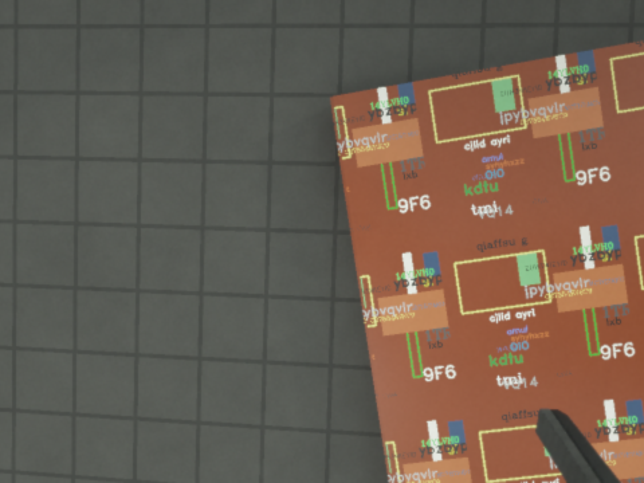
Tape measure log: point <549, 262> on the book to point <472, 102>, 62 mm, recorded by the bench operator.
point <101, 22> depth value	205 mm
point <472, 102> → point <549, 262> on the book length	62 mm
